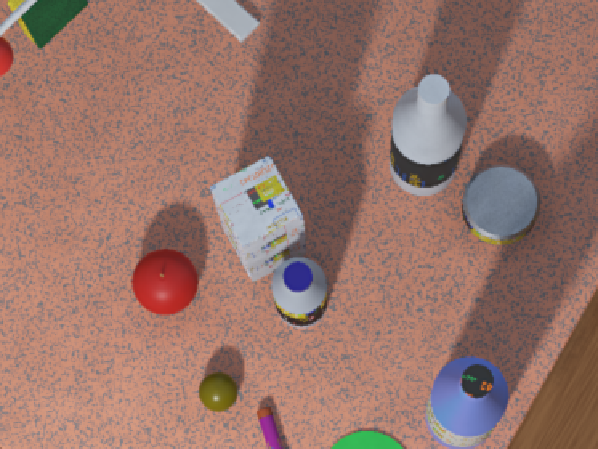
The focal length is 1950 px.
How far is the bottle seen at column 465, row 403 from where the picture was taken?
It's 188cm away.

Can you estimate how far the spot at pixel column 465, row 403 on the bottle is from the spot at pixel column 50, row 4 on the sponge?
roughly 56cm

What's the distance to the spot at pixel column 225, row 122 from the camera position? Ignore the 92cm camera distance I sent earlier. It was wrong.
219cm from the camera.

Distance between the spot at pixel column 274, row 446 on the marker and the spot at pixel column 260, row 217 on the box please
I get 28cm.

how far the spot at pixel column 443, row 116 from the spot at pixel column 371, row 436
roughly 38cm

